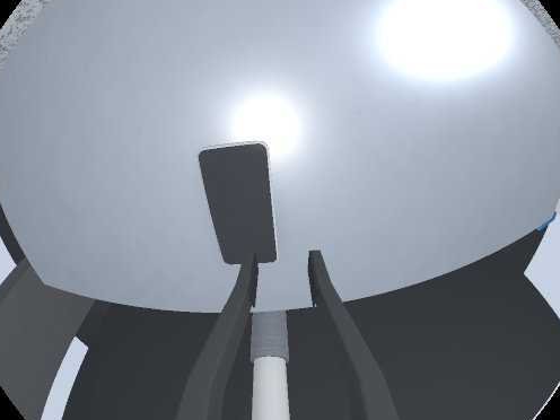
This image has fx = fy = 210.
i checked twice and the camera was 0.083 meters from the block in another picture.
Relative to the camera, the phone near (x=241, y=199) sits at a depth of 0.206 meters.
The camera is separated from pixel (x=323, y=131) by 0.185 meters.
